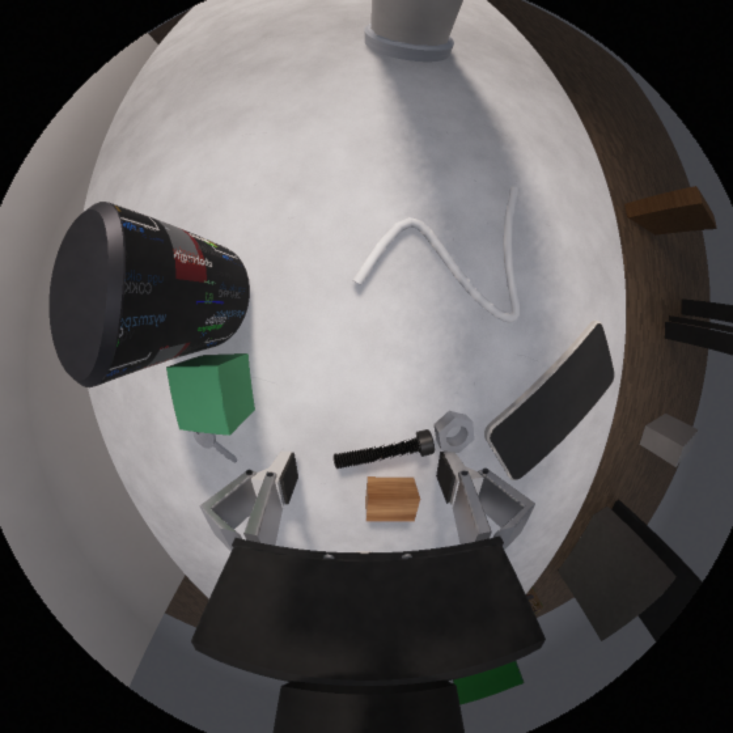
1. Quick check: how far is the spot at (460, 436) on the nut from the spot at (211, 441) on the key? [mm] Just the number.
196
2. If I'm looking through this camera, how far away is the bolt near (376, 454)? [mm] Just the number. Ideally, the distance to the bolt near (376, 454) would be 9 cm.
163
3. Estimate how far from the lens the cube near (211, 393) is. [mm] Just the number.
121
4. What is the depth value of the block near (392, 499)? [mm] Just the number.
156
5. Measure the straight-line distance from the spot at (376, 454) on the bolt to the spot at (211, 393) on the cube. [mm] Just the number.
112
